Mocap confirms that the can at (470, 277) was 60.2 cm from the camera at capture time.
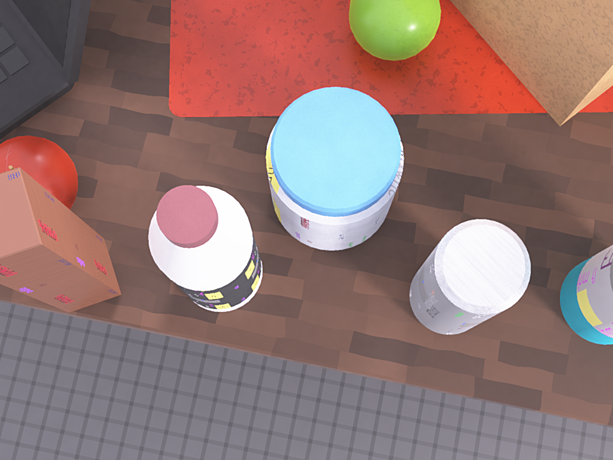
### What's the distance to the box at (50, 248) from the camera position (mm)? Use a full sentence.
The box at (50, 248) has a depth from the camera of 561 millimetres.

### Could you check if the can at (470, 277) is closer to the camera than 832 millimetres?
yes

